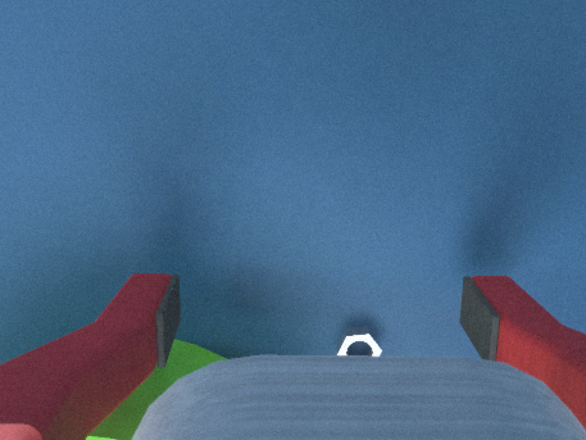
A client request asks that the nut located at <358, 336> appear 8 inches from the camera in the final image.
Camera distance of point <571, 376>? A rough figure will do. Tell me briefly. Somewhere near 5 inches.
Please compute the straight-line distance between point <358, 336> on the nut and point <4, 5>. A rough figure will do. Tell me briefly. About 4 inches, straight-line.
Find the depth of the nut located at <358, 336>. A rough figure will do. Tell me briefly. Approximately 7 inches.
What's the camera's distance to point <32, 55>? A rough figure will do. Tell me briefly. Close to 7 inches.
